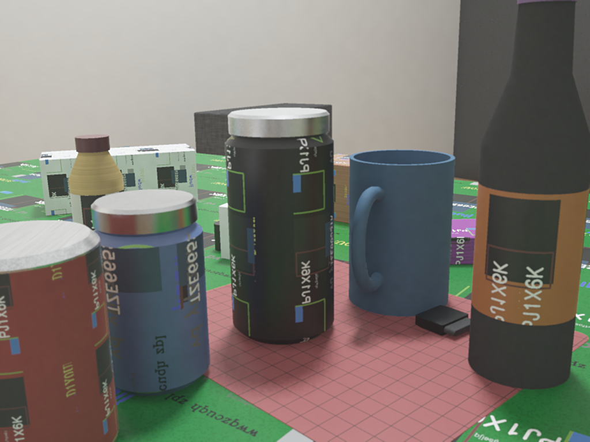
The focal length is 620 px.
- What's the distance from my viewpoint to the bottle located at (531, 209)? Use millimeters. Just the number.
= 334
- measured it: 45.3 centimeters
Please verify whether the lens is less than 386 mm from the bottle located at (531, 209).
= No
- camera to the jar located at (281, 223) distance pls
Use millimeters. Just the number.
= 534
